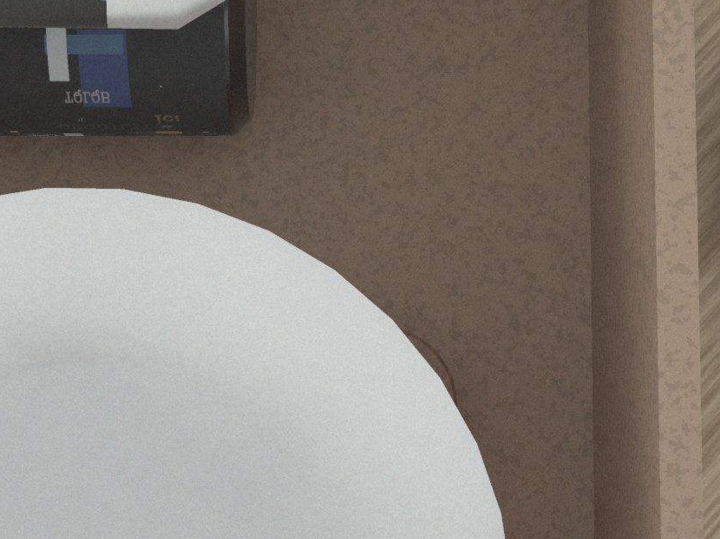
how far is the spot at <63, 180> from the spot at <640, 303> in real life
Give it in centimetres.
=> 18
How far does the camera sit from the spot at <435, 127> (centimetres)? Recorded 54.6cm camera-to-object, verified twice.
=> 54.6
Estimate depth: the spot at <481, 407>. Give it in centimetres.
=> 53.7
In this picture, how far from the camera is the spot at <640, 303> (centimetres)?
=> 44.7
